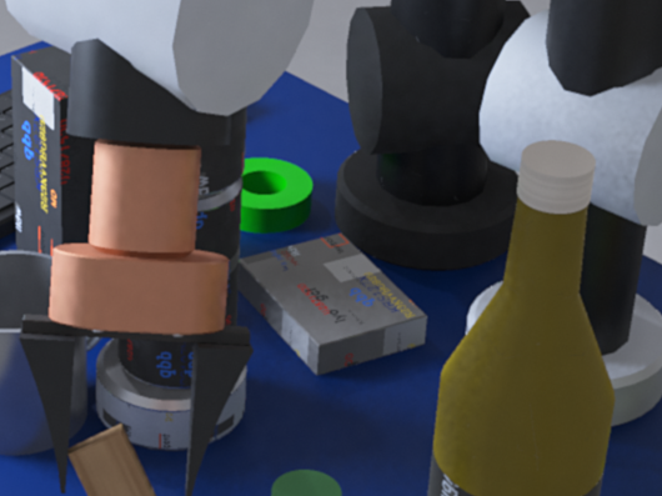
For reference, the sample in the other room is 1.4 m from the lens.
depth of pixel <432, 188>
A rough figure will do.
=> Roughly 1.28 m from the viewpoint.
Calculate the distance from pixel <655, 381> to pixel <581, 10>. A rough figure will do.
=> About 0.24 m, straight-line.
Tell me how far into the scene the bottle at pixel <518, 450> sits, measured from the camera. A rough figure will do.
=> I'd estimate 0.84 m.
